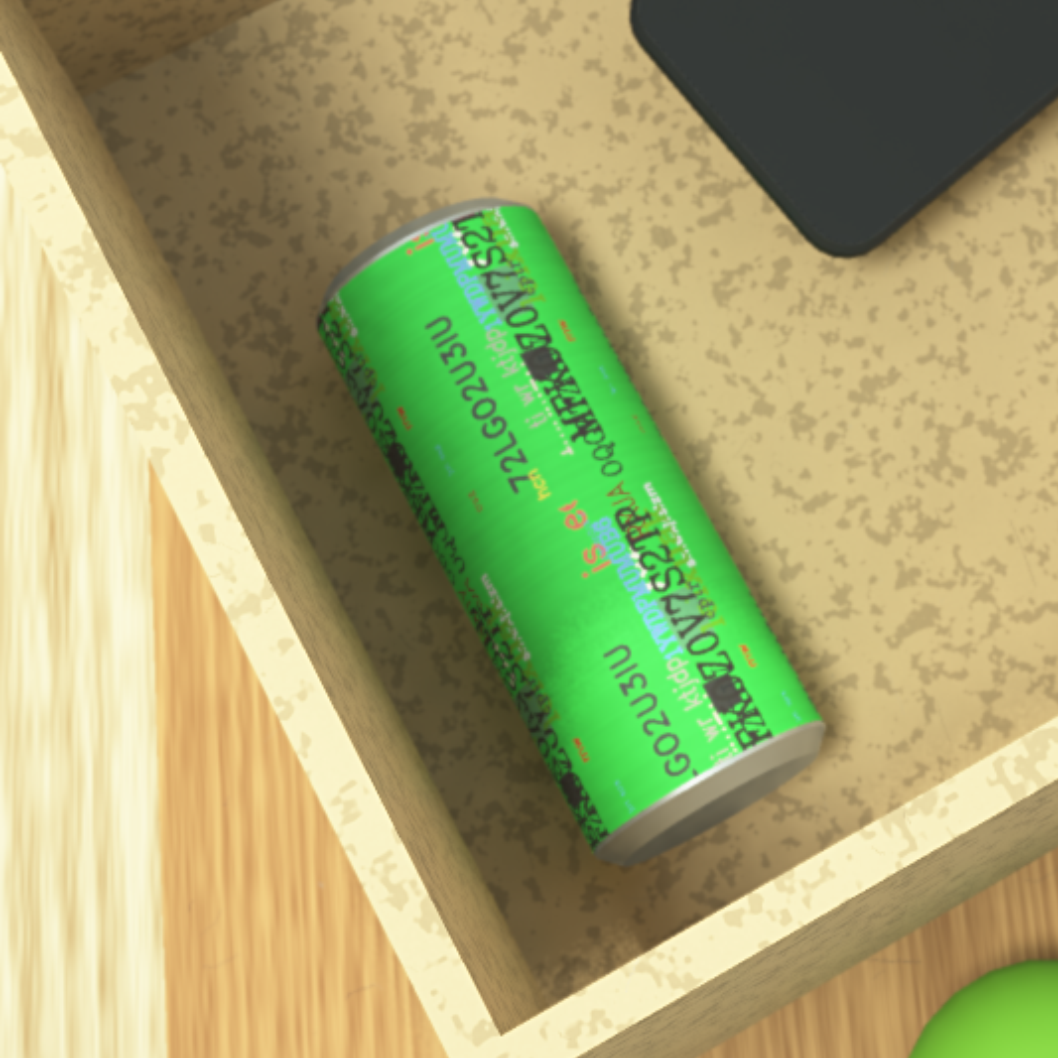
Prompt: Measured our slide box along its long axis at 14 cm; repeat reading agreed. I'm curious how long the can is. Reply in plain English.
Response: Somewhere around 14 cm.

